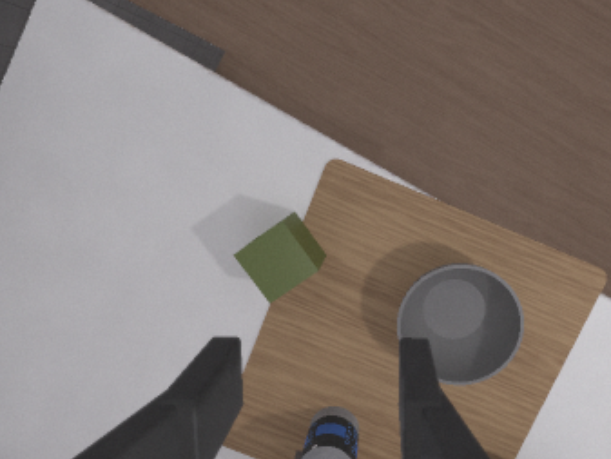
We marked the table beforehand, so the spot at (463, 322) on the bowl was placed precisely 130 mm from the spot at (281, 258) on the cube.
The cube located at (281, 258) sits 284 mm from the camera.
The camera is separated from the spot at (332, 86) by 791 mm.
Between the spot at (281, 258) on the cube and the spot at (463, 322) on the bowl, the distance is 130 mm.
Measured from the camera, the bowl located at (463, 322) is 306 mm away.
